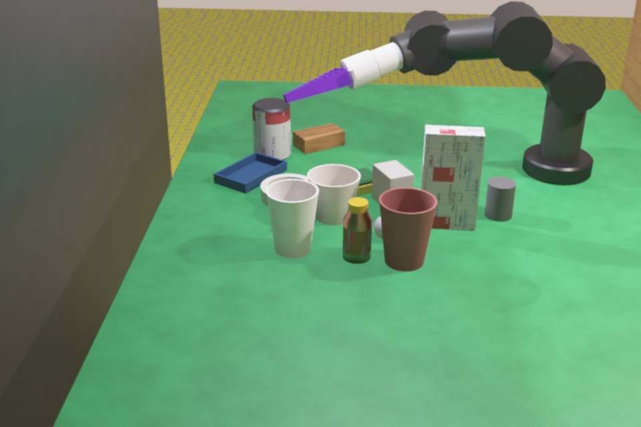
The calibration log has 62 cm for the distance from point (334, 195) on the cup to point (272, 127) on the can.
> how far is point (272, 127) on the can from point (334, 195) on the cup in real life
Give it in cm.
62 cm
